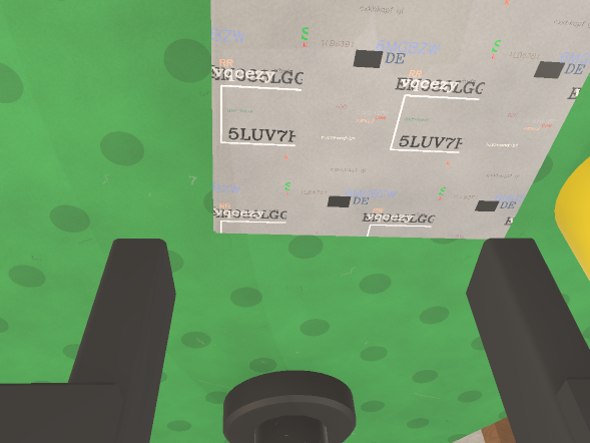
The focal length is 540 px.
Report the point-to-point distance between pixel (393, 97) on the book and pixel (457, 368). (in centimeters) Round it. 24
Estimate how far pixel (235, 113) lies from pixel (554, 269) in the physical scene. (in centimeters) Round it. 21
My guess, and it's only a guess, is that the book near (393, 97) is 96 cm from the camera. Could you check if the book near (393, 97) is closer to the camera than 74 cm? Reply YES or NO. YES
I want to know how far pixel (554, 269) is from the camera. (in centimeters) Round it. 29
